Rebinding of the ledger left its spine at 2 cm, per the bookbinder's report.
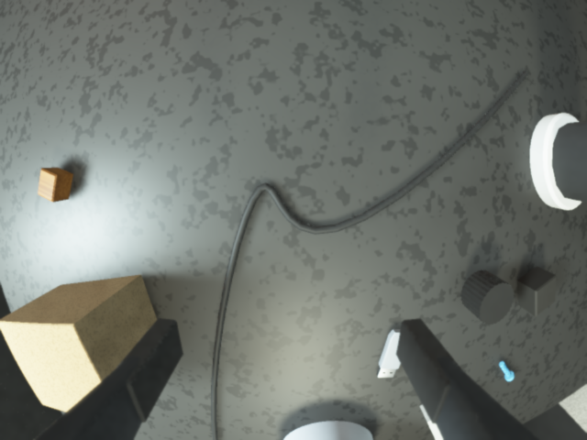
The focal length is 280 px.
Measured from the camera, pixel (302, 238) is 20 cm away.
